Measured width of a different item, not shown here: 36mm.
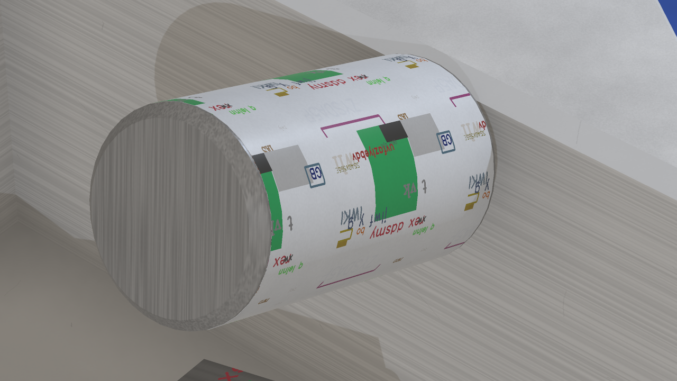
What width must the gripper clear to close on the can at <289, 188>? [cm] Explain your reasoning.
Depth ~ 82.7 cm
Endpoints: (270, 79), (315, 295)
Apparent size = sqrt((315 - 270)**2 + (295 - 79)**2) = 221 px
Focal length ~ 2830 px
Physical size = depth * apparent size / focal length = 82.7 * 221 / 2830 = 6.5 cm
